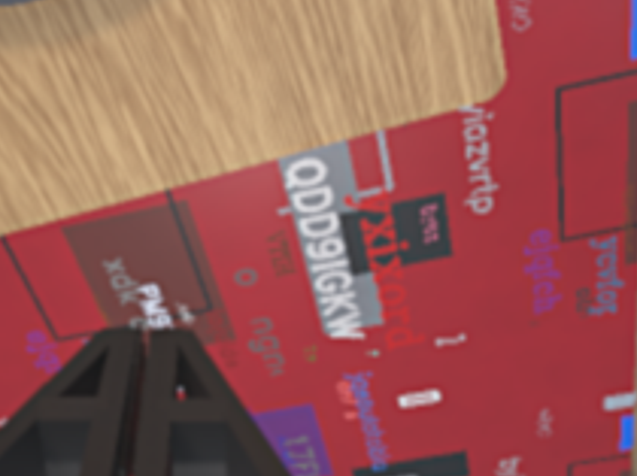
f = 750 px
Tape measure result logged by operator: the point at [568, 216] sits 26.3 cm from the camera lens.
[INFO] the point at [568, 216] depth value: 26.3 cm.
